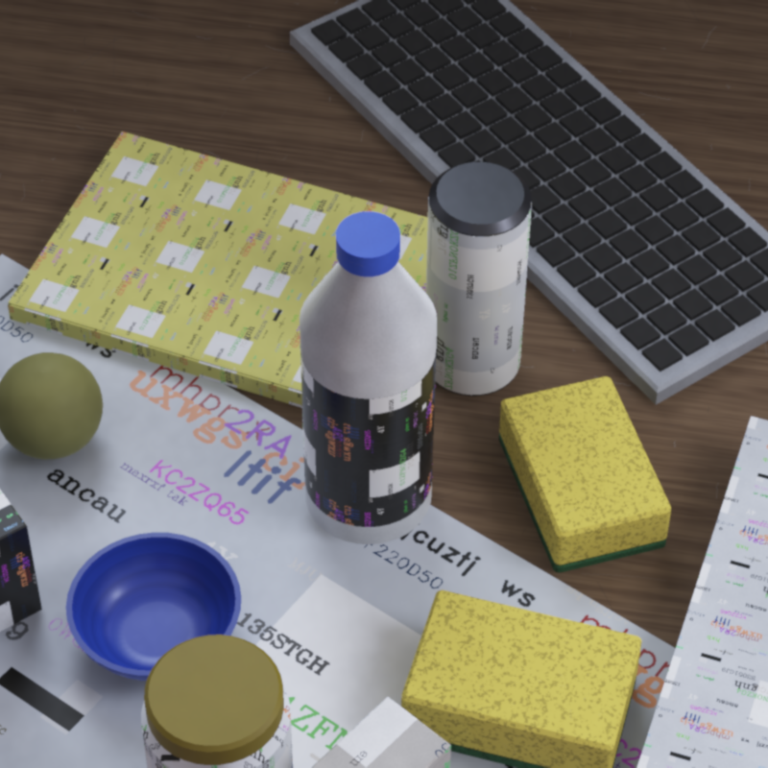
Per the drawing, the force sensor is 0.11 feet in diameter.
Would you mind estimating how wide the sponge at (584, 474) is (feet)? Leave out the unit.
0.2
